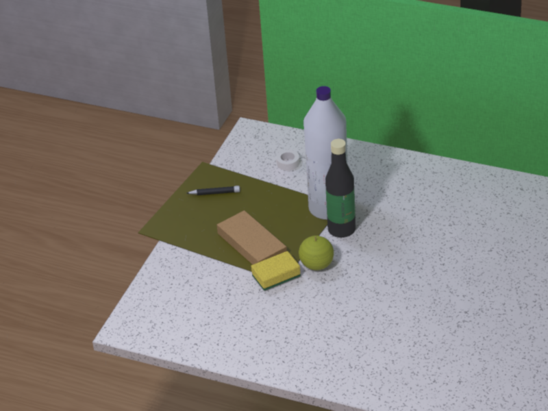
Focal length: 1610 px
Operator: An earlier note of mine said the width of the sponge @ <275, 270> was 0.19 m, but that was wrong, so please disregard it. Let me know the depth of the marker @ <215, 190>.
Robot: 3.53 m
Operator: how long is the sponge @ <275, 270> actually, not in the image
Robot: 0.09 m
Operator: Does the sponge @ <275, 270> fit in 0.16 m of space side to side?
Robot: Yes
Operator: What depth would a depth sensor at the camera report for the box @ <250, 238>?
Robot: 3.38 m
